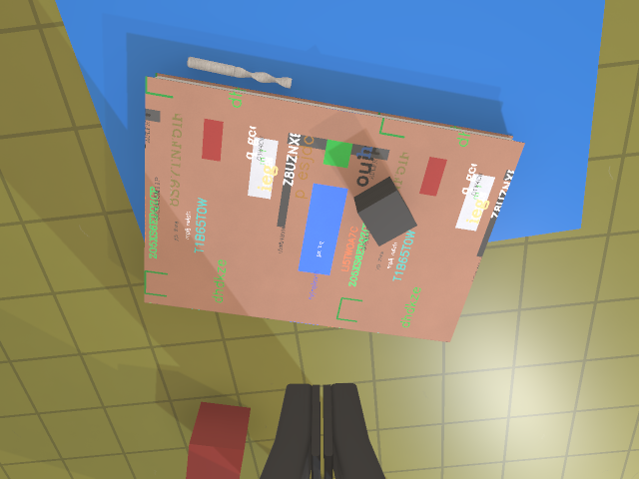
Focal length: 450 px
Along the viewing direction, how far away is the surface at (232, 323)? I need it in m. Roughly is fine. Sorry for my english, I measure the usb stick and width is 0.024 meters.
0.36

